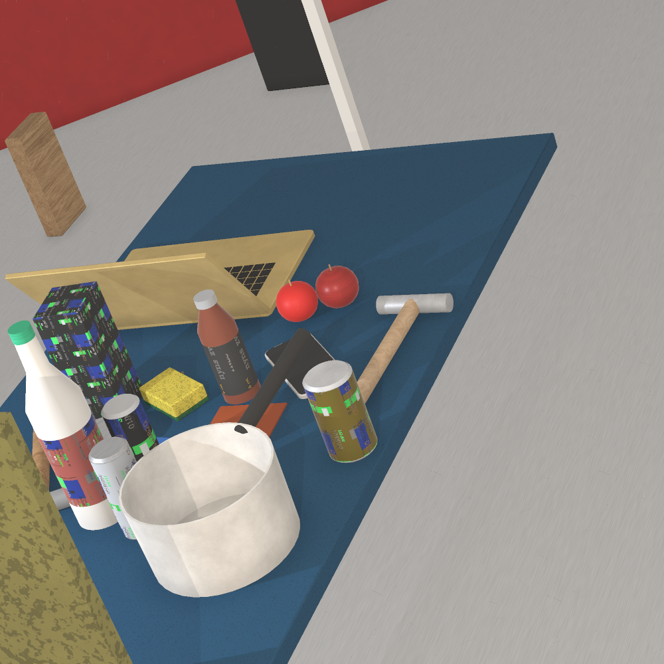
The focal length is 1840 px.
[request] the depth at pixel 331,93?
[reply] Its depth is about 18.2 feet.
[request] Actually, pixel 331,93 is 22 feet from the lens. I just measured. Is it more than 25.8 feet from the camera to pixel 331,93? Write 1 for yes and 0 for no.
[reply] 0
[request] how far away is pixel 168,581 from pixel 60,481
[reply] It comes to 1 foot.
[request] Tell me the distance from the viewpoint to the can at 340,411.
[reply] The camera is 9.2 feet from the can at 340,411.
